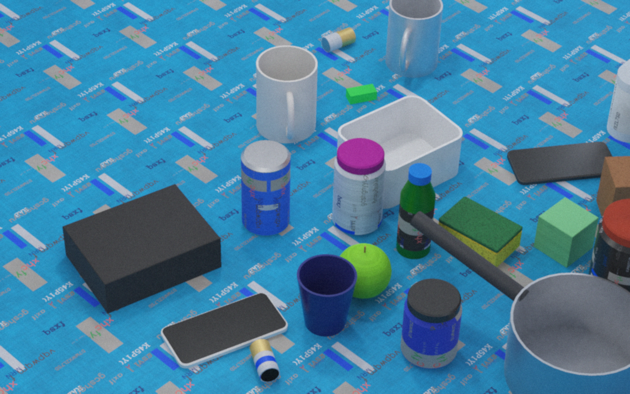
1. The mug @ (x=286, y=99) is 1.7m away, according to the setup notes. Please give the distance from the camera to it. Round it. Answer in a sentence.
The camera is separated from the mug @ (x=286, y=99) by 1.7m.
